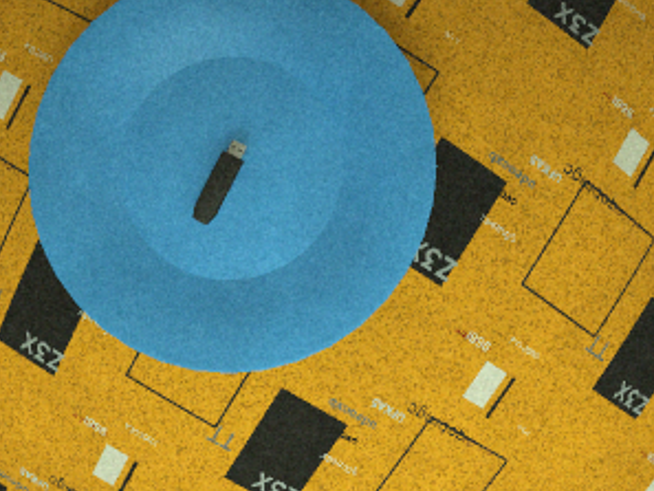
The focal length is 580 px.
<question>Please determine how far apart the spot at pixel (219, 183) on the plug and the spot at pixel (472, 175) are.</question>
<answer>4.9 inches.</answer>
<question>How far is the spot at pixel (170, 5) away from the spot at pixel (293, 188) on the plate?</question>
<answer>4.3 inches.</answer>
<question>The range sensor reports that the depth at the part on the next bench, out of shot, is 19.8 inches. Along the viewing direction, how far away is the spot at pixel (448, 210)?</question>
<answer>11.3 inches.</answer>
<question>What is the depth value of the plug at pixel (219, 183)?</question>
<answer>10.7 inches.</answer>
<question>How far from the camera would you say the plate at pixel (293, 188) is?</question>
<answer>11 inches.</answer>
